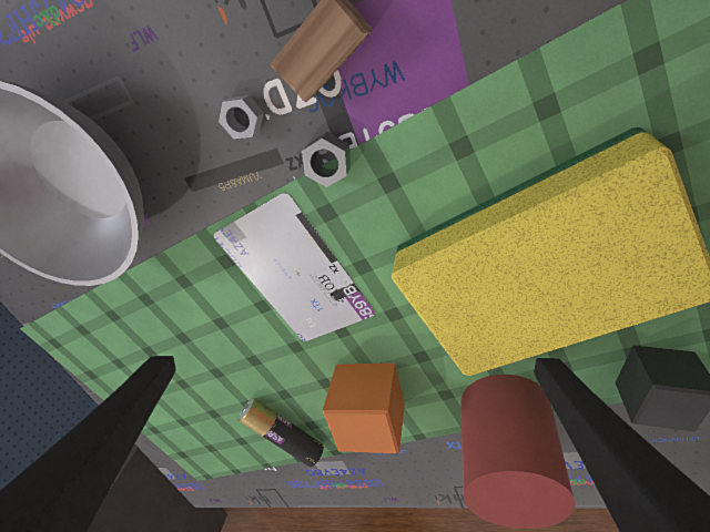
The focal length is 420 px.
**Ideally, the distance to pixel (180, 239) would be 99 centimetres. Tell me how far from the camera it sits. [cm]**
I'd say 23.8 centimetres.

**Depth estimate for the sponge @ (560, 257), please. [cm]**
Somewhere near 17.1 centimetres.

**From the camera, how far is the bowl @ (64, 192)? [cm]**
I'd say 22.9 centimetres.

